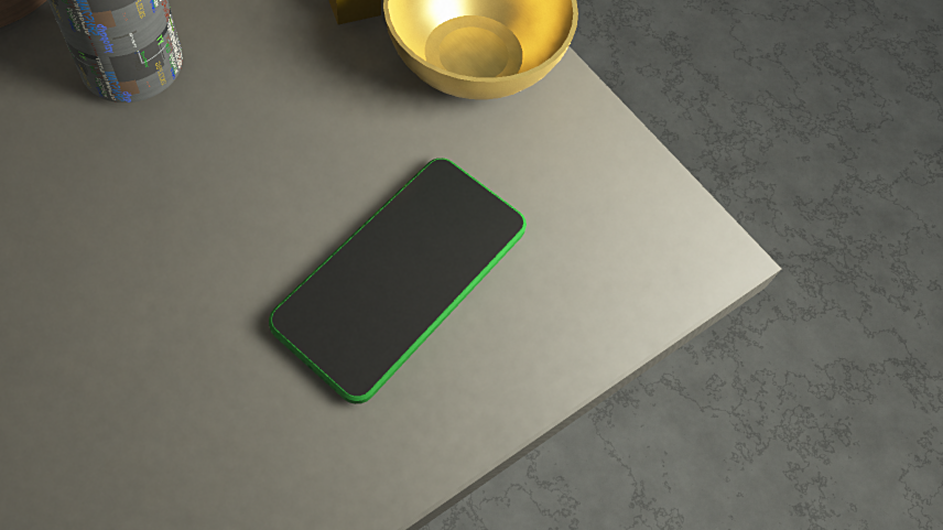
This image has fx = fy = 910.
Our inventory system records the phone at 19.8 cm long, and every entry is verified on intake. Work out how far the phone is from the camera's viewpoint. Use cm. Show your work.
Real size = 19.8 cm (given)
Endpoints: (309, 367), (481, 184)
Apparent size = sqrt((481 - 309)**2 + (367 - 184)**2) = 251 px
Depth = focal length * real size / apparent size = 910 * 19.8 / 251 = 71.8 cm
